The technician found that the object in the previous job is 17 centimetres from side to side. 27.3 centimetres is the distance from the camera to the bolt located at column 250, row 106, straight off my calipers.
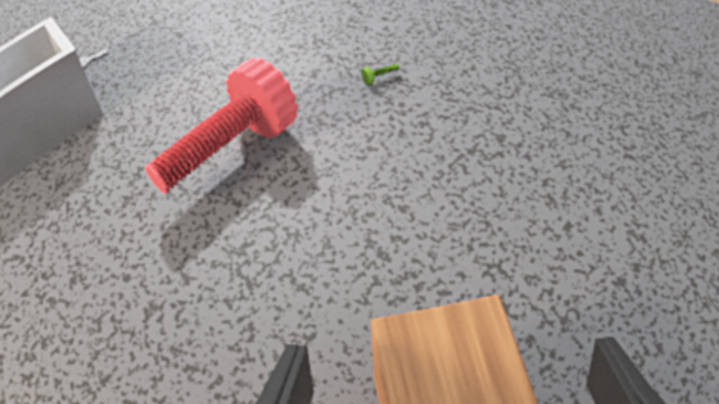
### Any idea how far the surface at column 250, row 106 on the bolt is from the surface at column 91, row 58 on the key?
21.5 centimetres

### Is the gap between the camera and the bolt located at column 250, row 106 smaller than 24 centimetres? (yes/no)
no

